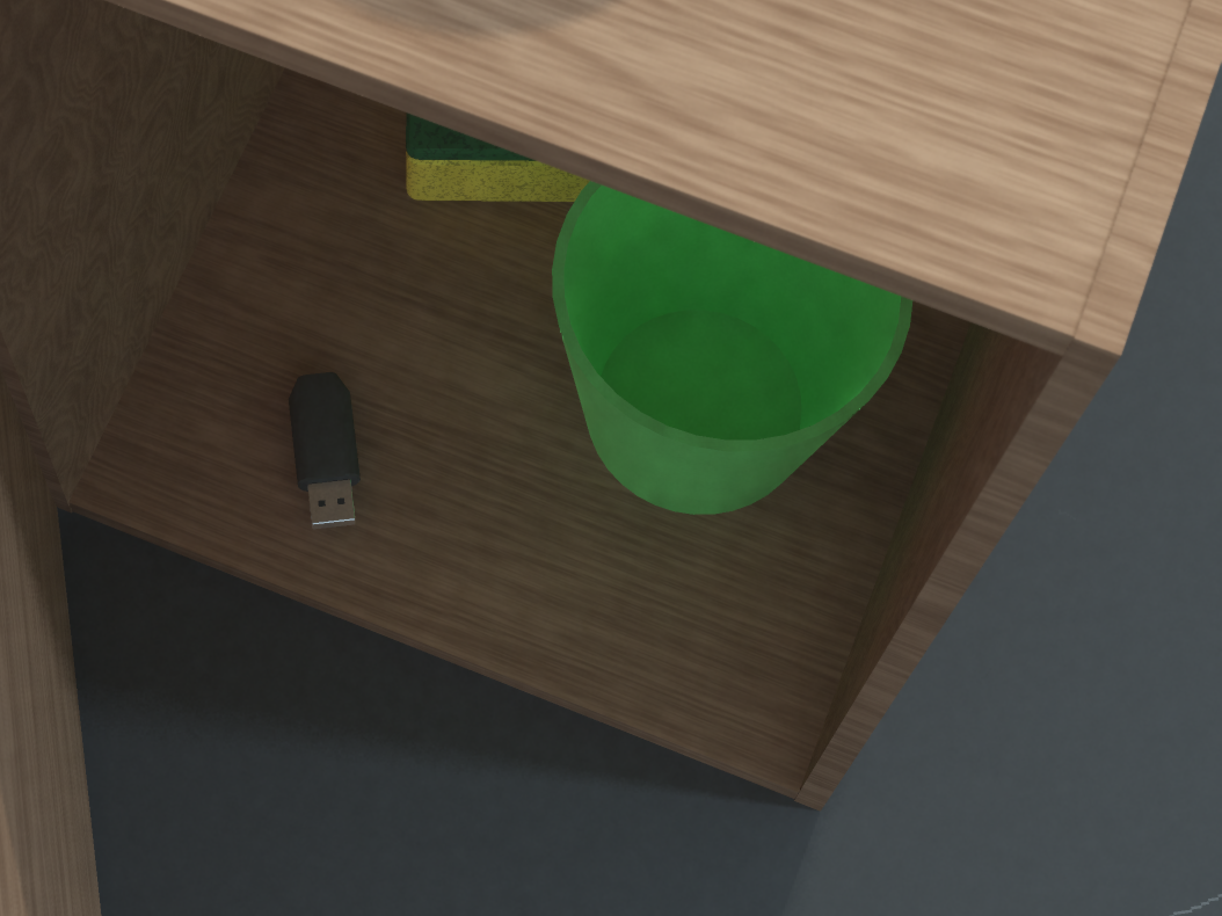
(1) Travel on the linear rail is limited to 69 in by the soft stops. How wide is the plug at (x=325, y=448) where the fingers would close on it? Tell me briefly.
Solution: About 0.7 in across.
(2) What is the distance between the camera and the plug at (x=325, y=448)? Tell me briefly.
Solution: Somewhere near 27.1 in.
